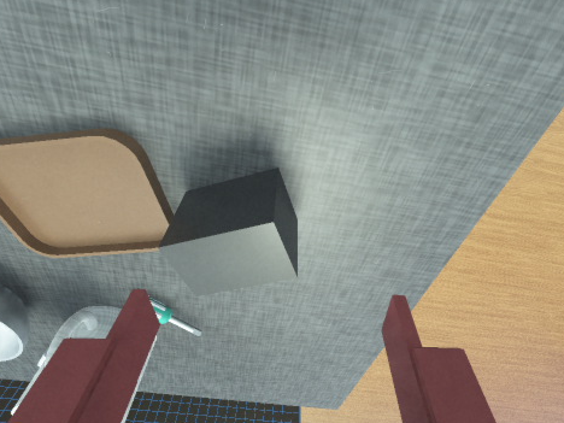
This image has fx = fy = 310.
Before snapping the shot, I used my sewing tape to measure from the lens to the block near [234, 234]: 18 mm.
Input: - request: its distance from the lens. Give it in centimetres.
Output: Roughly 17.5 cm. The 18 mm figure must have the wrong number or unit.
